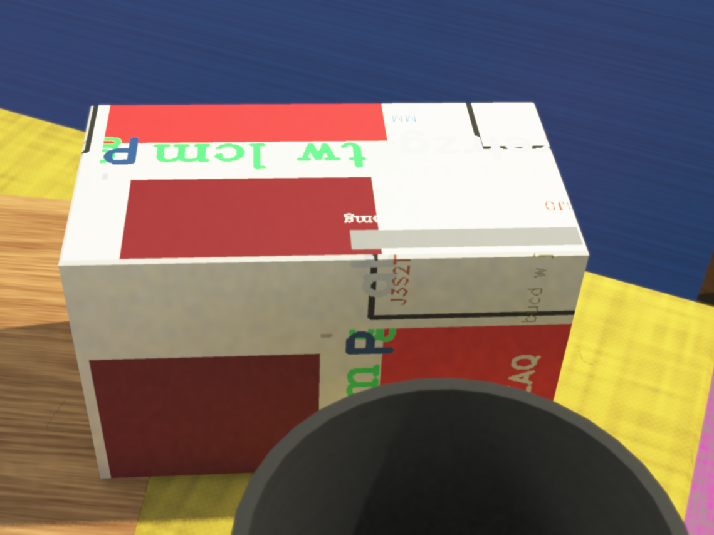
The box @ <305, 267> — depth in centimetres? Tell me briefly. 24.4 cm or so.
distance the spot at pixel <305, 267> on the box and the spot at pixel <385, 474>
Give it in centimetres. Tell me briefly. I'd say 5.4 cm.
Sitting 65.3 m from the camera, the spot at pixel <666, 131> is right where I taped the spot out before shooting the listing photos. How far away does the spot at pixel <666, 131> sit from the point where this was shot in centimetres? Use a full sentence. About 65.3 cm, going by the photo. Is 65.3 m a typo?
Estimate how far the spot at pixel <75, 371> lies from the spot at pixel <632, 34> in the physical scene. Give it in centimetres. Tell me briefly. I get 42.7 cm.
